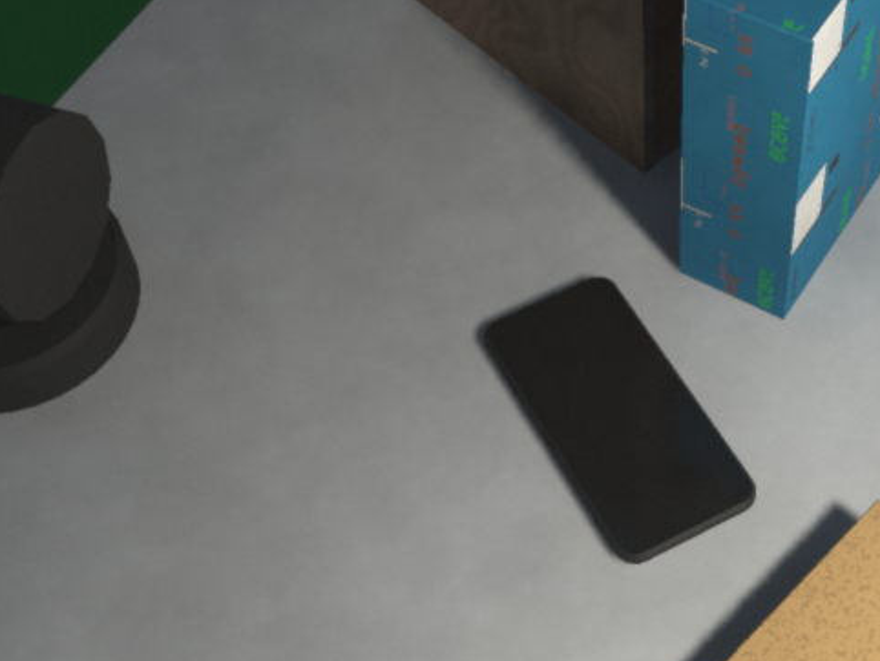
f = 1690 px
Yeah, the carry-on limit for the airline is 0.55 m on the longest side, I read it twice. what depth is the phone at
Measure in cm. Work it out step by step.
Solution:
Physical size ≈ 7.4 cm
Edge pixels: (556, 456), (679, 378)
Apparent size = √((679 − 556)² + (456 − 378)²) = 146 px
Distance from the camera = focal length × physical size ÷ apparent size = 1690 × 7.4 ÷ 146 = 85.7 cm
